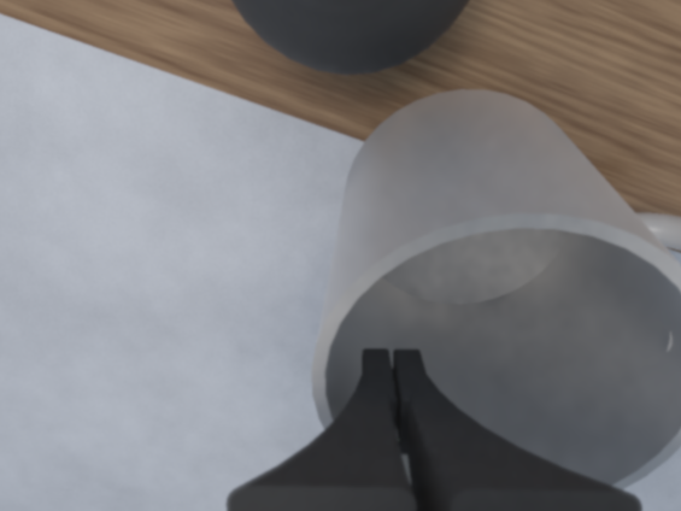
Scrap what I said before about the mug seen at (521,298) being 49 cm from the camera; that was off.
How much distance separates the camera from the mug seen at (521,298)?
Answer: about 21 cm
